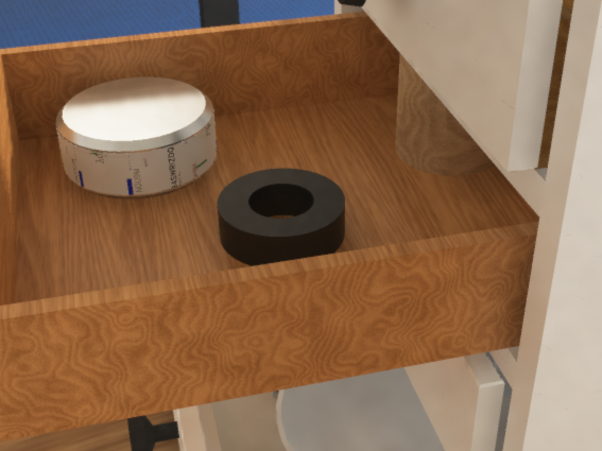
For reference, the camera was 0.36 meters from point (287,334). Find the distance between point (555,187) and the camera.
0.329 meters
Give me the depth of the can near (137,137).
0.478 meters
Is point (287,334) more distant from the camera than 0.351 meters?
yes
